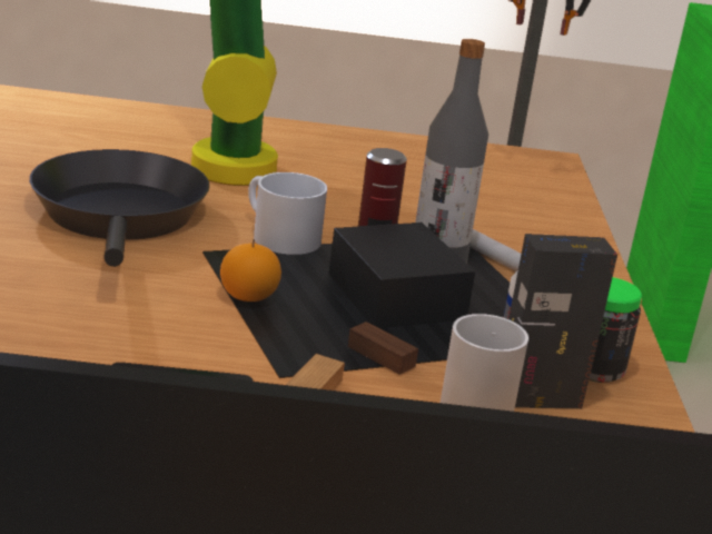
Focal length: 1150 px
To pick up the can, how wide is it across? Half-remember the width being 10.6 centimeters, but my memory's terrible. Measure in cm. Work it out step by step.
Distance from the camera ≈ 150.7 cm
Edge pixels: (362, 185), (402, 190)
Size in the image = sqrt((402 - 362)^2 + (190 - 185)^2) = 40 px
True size = distance from the camera * size in the image / focal length = 150.7 * 40 / 1150 = 5.2 cm
